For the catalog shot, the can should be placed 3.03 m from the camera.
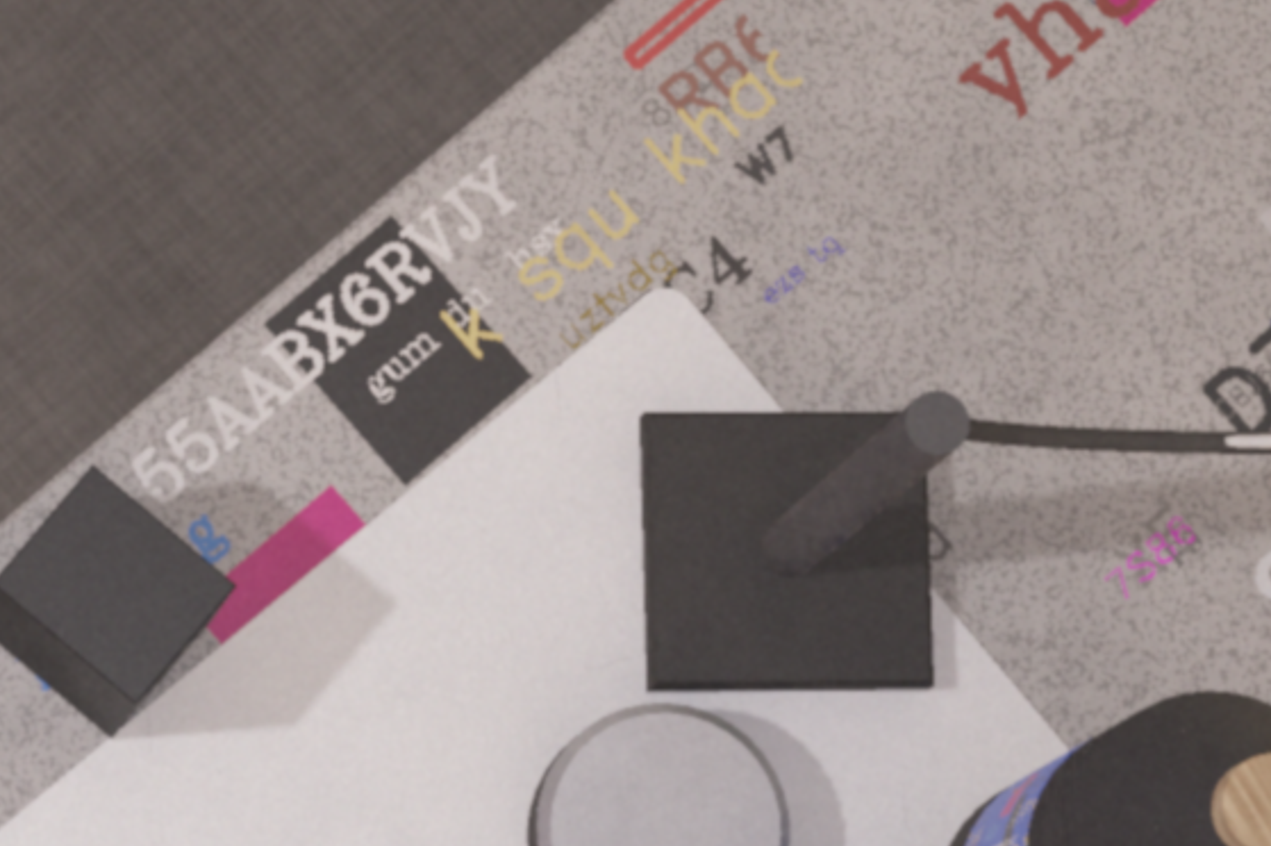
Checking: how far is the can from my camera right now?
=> 2.65 m.
